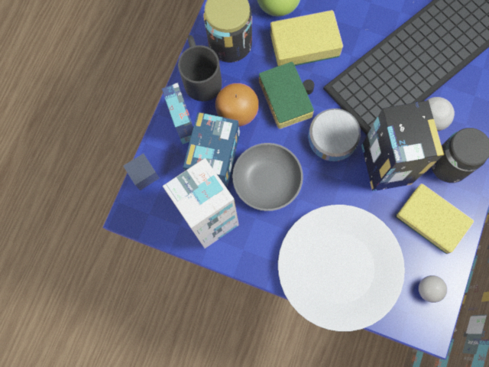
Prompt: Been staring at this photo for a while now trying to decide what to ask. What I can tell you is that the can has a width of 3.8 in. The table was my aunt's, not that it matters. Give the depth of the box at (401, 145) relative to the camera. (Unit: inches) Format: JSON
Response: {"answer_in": 35.1}

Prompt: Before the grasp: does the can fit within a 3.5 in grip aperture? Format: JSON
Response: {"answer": false}

